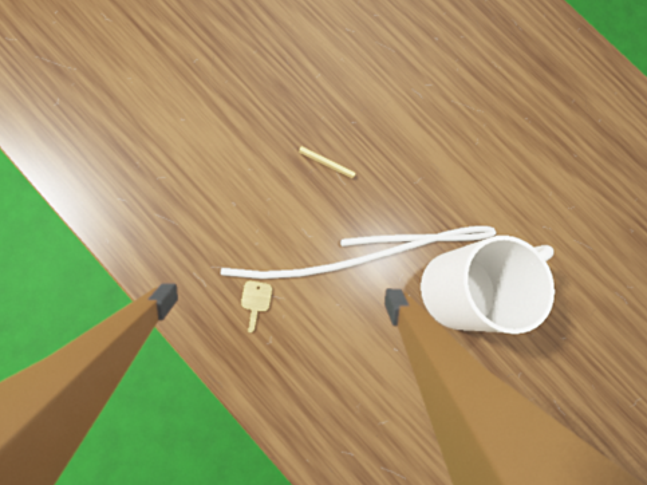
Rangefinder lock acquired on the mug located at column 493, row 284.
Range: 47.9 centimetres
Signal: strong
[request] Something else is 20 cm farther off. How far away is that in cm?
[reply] 67.9 cm
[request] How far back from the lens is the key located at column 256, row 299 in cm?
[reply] ~42.5 cm
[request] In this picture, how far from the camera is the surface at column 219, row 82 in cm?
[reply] ~47.4 cm
